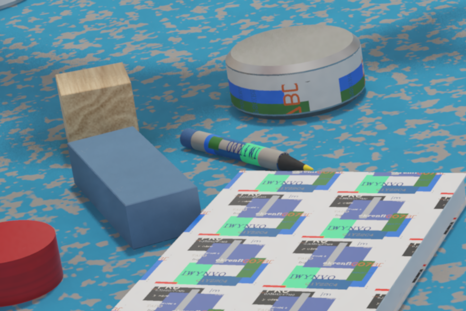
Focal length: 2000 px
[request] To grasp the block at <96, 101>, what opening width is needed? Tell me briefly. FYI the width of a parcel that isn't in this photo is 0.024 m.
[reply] Somewhere near 0.043 m.
